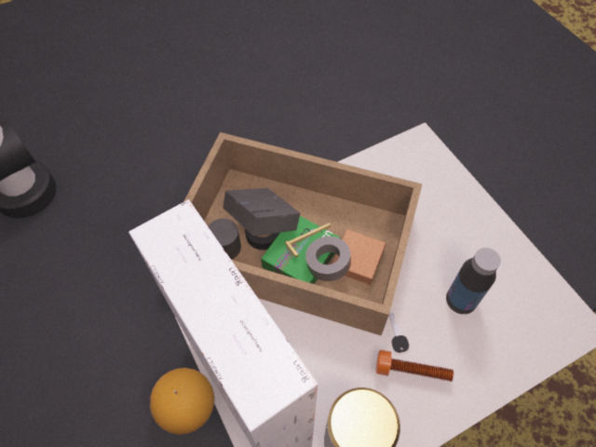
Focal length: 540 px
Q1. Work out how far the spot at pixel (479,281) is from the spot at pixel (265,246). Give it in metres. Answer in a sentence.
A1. A string stretched from the spot at pixel (479,281) to the spot at pixel (265,246) would measure 0.289 m.

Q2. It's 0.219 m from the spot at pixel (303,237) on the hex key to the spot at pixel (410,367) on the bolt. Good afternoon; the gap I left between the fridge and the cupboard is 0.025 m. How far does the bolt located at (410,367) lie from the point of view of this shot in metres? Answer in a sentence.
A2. The z-distance from the camera to the bolt located at (410,367) is 0.658 m.

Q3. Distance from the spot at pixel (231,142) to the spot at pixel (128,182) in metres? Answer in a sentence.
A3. A straight line from the spot at pixel (128,182) to the spot at pixel (231,142) would be 0.184 m long.

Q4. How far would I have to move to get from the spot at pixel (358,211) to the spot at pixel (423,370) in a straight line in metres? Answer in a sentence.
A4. The 3D distance between the spot at pixel (358,211) and the spot at pixel (423,370) comes to 0.251 m.

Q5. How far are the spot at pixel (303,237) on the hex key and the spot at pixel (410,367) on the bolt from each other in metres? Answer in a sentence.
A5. Measured in 3D, the distance from the spot at pixel (303,237) on the hex key to the spot at pixel (410,367) on the bolt is 0.219 m.

